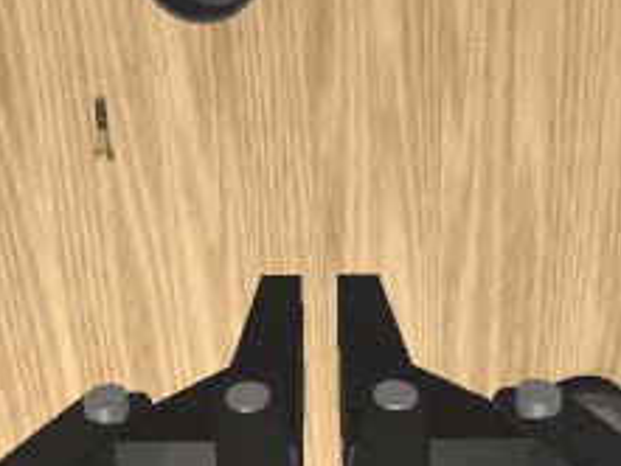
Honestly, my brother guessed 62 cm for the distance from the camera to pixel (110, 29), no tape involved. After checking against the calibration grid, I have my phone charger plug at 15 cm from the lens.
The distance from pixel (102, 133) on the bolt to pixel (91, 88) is 3.2 cm.
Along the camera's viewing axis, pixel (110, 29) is 45.7 cm out.
